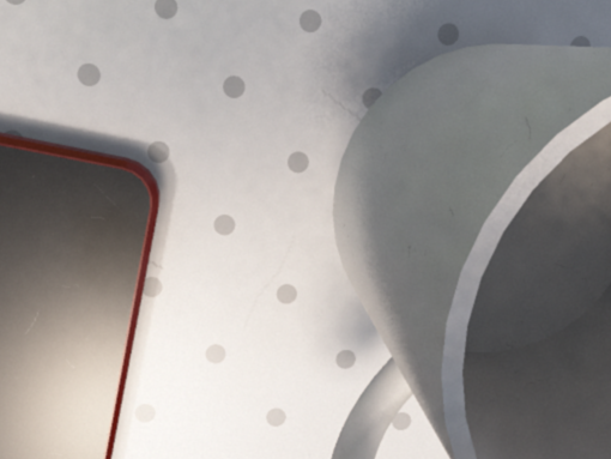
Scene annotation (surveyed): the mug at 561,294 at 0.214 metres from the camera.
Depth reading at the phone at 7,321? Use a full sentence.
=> The phone at 7,321 has a depth from the camera of 0.196 metres.
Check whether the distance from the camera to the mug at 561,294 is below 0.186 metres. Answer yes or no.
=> no
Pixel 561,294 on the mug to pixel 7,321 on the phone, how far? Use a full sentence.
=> Measured in 3D, the distance from pixel 561,294 on the mug to pixel 7,321 on the phone is 0.134 metres.
